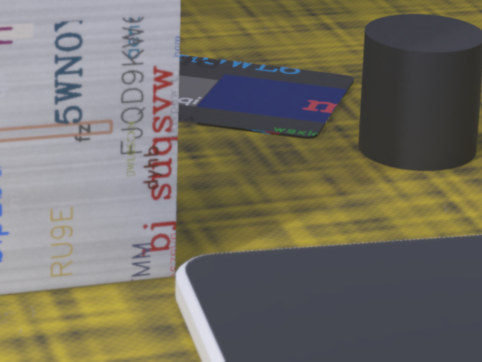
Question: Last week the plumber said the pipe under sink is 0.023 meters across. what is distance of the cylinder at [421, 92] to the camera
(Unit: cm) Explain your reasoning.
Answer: Real size ≈ 3.2 cm
Edge pixels: (361, 88), (480, 96)
Apparent size = √((480 - 361)² + (96 - 88)²) = 119 px
Focal length ≈ 1920 px
Depth = focal length · real size / apparent size = 1920 · 3.2 / 119 = 51.6 cm
